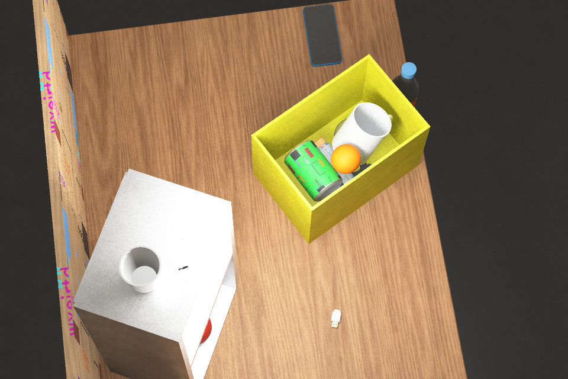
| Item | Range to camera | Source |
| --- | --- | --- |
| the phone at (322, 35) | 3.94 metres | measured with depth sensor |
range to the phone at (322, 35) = 3.94 metres
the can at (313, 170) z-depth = 3.57 metres
